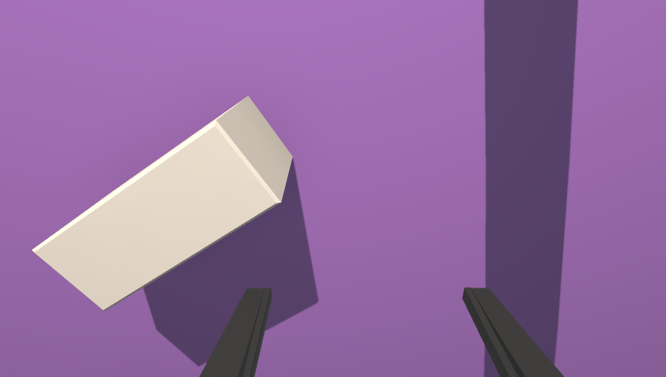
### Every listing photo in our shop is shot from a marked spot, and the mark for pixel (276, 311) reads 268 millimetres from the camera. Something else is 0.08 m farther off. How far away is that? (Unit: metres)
0.348 m.

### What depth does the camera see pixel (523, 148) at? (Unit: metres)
~0.222 m.

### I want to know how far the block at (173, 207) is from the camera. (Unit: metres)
~0.154 m.

